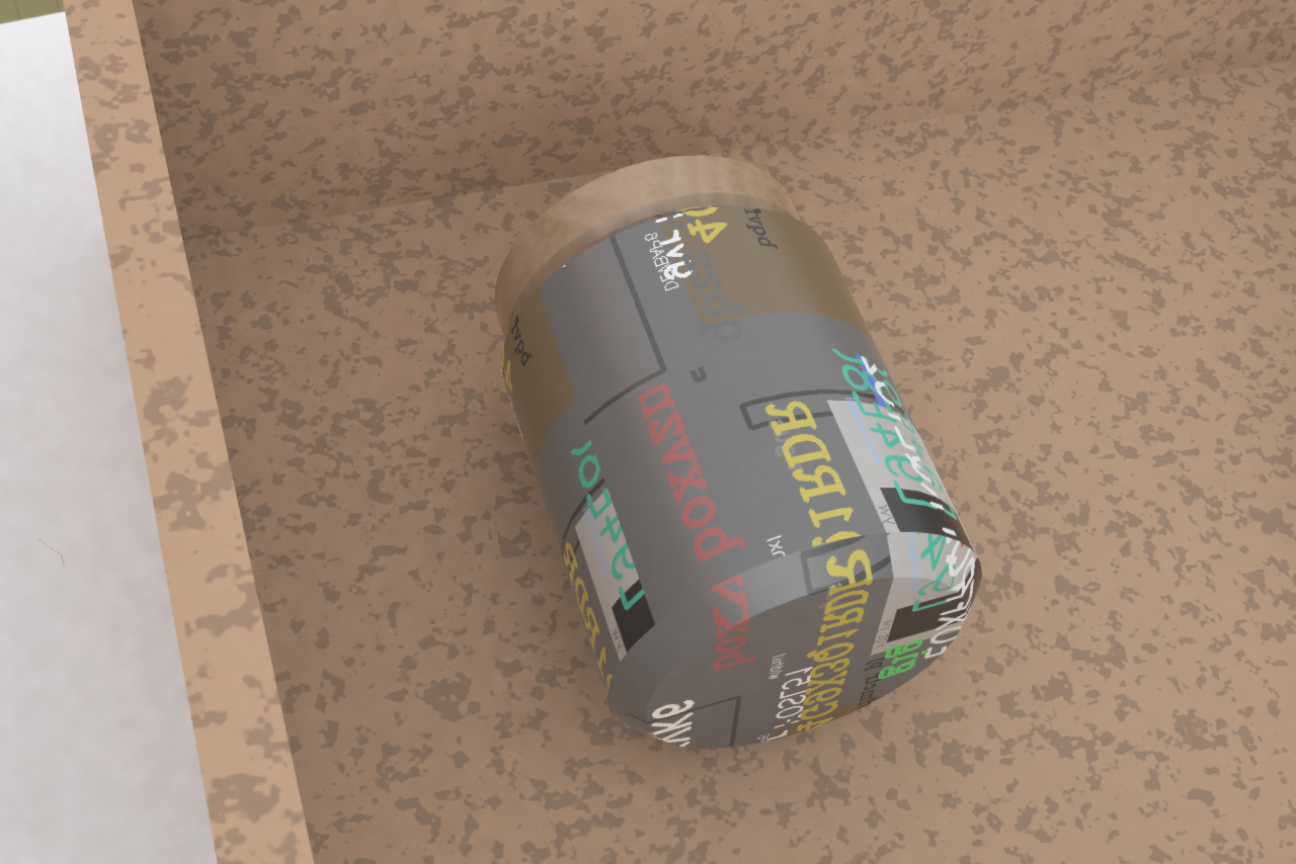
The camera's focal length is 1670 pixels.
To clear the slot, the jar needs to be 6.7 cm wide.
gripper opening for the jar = 7.6 cm
